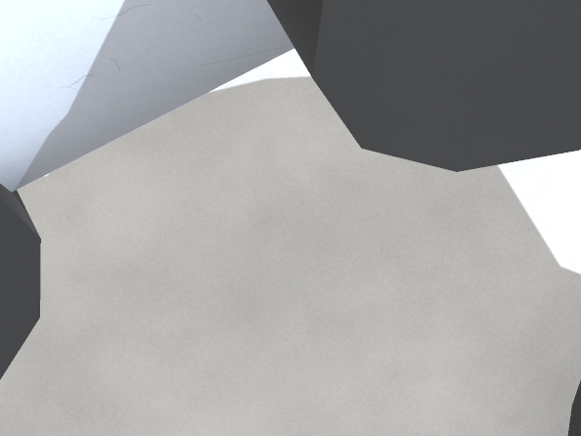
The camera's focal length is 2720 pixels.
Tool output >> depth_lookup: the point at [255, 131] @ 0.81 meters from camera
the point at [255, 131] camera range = 0.81 meters
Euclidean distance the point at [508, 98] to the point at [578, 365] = 0.367 meters
